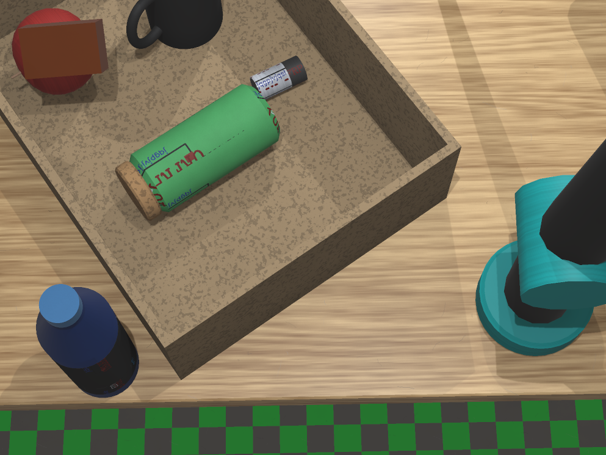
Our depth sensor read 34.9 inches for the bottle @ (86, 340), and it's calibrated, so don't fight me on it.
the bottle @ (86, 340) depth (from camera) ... 34.9 inches
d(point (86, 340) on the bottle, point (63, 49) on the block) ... 11.2 inches
